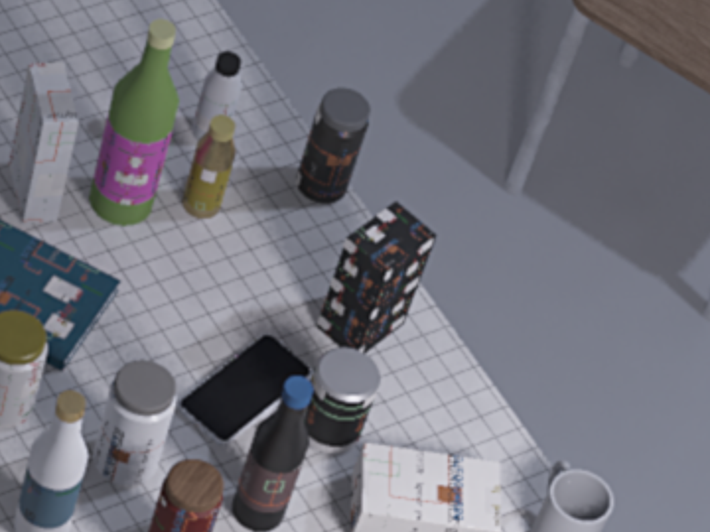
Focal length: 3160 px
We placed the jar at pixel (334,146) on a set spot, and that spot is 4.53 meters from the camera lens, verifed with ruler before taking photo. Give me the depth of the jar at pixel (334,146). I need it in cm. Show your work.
Depth = 453.0 cm (given)
No estimate is needed, so the answer is 453.0 cm.
